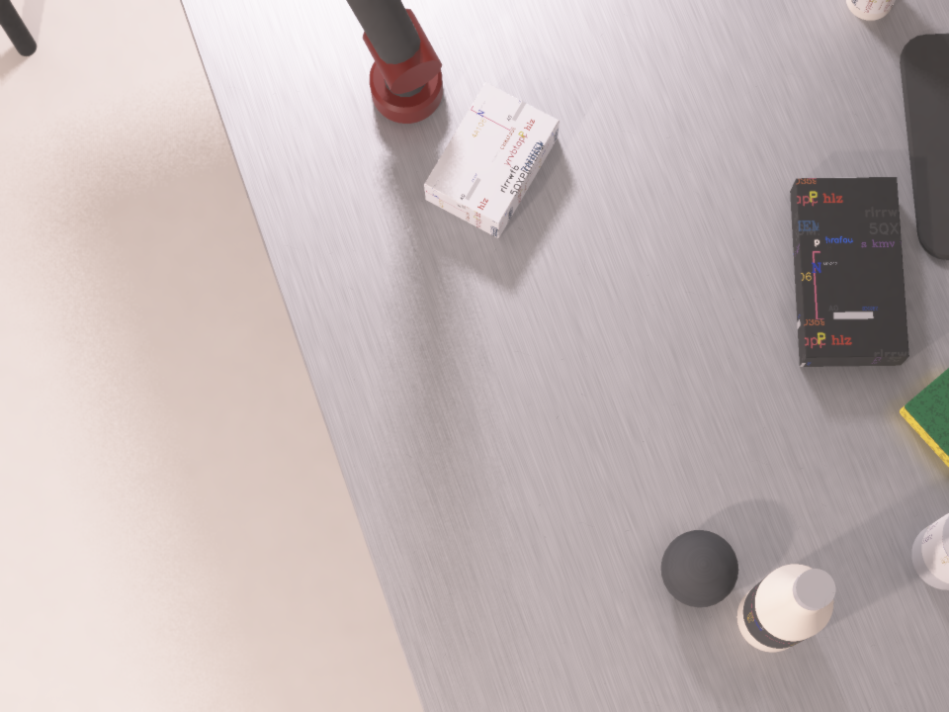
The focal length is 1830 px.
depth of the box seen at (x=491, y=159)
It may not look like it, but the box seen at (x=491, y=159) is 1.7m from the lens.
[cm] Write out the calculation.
Distance from the camera = 170.0 cm (as stated)
So the depth is 170.0 cm.
